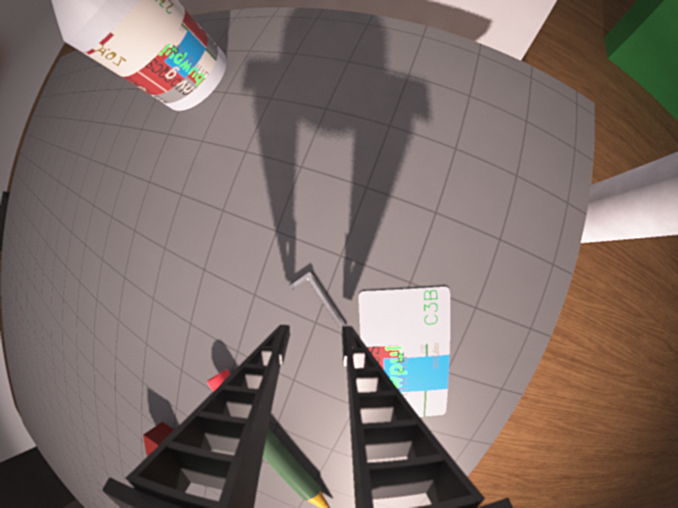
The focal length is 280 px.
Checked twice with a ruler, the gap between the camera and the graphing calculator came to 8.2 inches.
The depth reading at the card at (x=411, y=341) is 6.1 inches.
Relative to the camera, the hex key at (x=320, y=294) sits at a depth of 6.4 inches.
